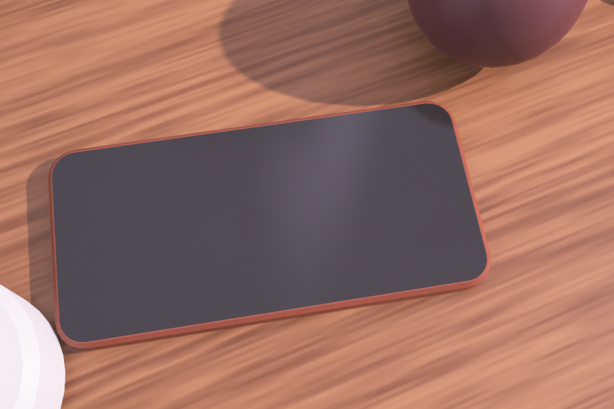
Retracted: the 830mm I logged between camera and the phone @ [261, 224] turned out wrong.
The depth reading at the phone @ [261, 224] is 268mm.
